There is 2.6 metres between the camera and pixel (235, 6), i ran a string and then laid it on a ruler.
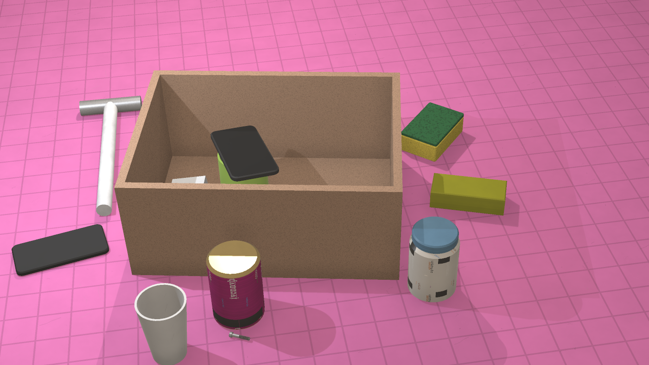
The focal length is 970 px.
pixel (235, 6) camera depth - 2.6 metres
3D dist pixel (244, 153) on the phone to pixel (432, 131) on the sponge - 0.43 metres
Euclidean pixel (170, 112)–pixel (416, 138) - 0.52 metres
